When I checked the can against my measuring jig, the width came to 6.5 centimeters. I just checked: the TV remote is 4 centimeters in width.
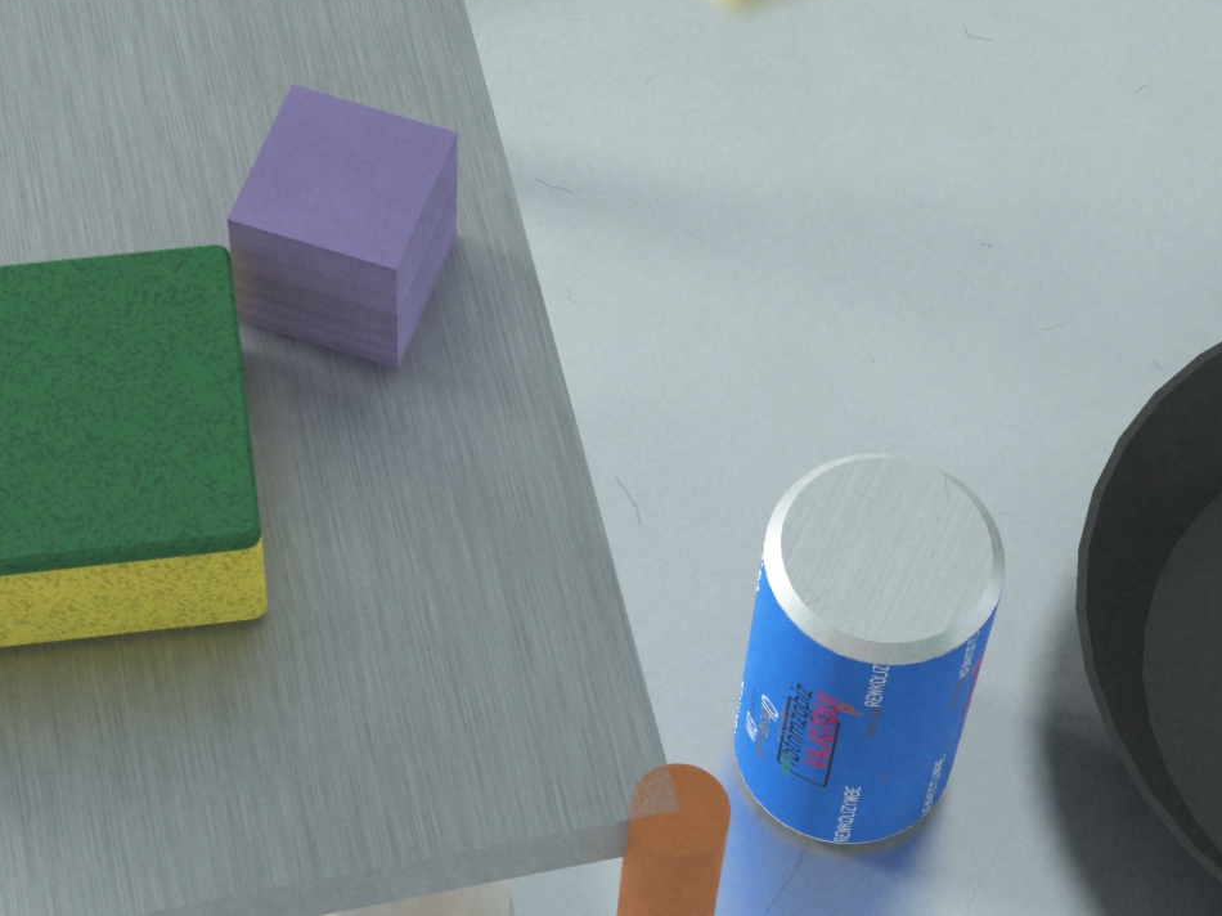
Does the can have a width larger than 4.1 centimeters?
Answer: Yes.
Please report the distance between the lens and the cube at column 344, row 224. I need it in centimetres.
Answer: Around 69.5 centimeters.
